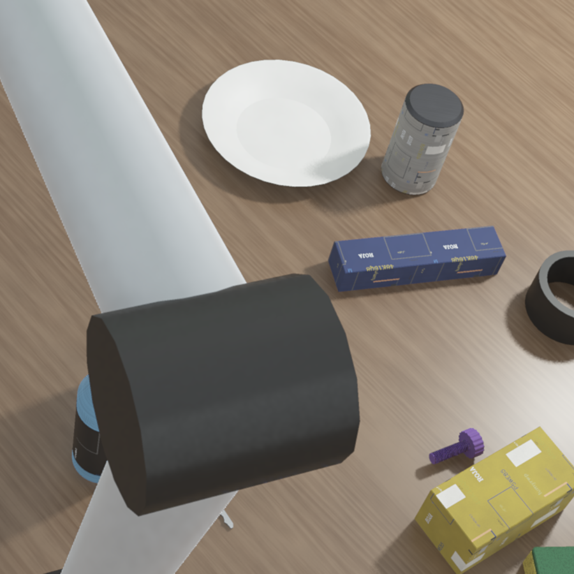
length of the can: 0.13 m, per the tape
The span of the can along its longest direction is 0.13 m.
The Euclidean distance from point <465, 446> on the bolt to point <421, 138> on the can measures 0.34 m.
